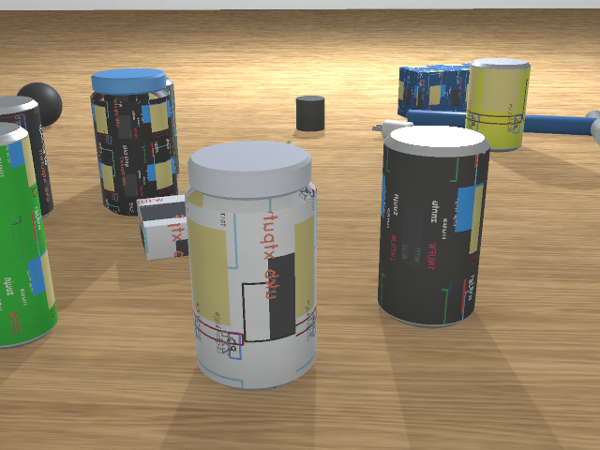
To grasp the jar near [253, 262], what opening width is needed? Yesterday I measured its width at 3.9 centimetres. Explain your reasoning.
True size ≈ 3.9 cm (your figure)
Answer: 3.9 cm
